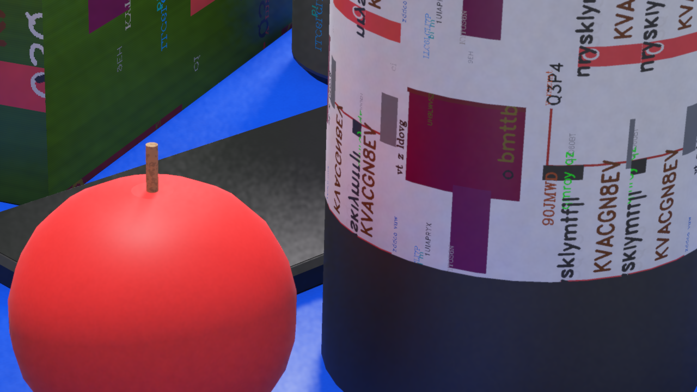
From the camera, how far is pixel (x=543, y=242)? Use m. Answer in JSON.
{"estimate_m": 0.406}

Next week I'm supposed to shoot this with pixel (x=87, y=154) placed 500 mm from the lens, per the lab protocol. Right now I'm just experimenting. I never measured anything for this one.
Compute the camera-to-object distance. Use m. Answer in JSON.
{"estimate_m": 0.545}

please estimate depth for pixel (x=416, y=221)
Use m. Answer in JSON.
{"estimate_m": 0.413}

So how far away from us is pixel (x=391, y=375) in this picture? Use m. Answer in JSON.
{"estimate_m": 0.431}

